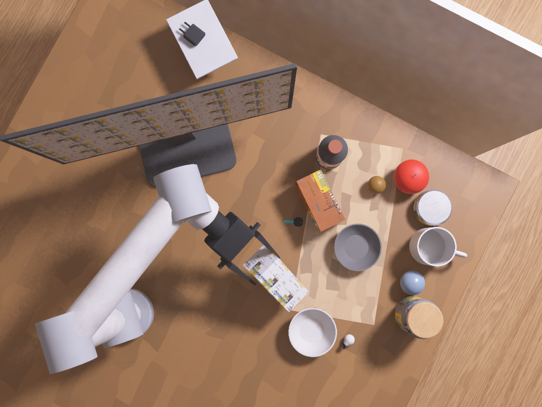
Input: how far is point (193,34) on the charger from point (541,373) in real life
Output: 1.82 metres.
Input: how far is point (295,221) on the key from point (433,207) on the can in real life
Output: 0.32 metres.
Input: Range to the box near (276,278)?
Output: 1.35 metres.
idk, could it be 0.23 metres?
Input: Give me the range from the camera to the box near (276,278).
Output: 1.35 metres.
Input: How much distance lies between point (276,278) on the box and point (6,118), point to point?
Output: 1.55 metres.
